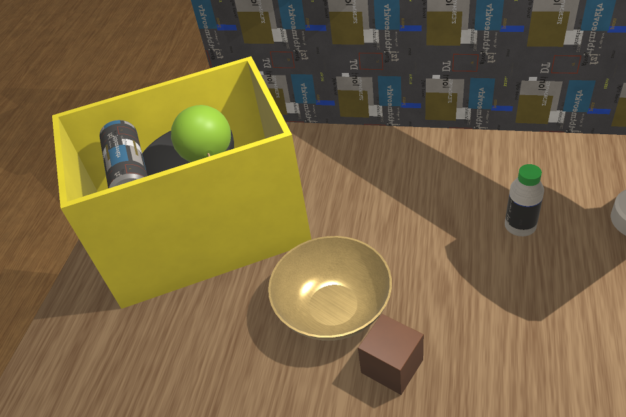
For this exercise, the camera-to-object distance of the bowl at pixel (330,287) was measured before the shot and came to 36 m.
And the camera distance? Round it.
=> 36 m can't be right. It looks like about 36 in.
